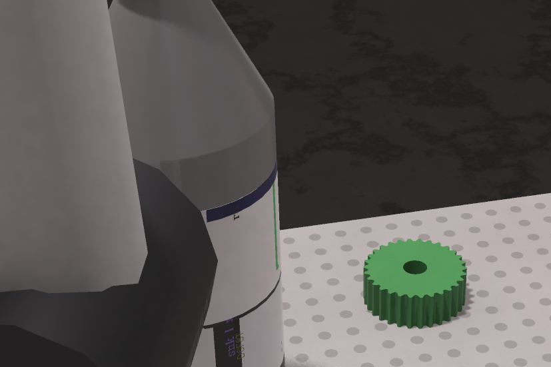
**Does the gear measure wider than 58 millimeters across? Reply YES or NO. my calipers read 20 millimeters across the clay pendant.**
NO

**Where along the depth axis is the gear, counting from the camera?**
~578 millimeters

